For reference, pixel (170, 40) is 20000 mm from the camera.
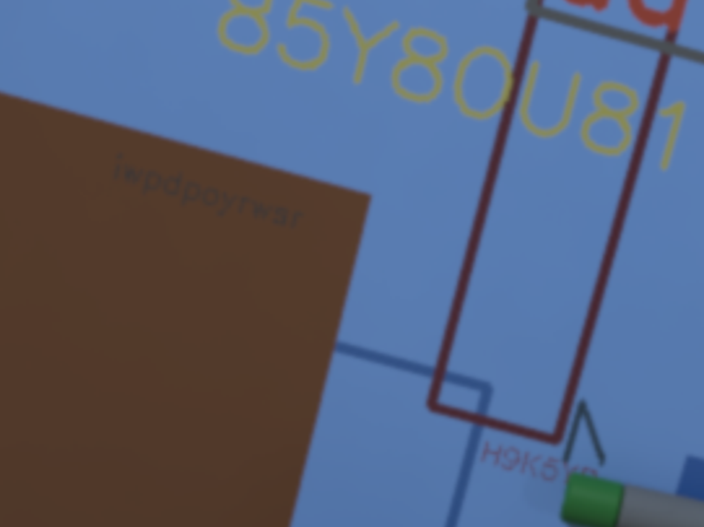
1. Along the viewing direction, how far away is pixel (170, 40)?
I think there's been a mix-up: it looks like 327 mm, not 20000 mm.
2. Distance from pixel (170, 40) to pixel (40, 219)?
Around 55 mm.
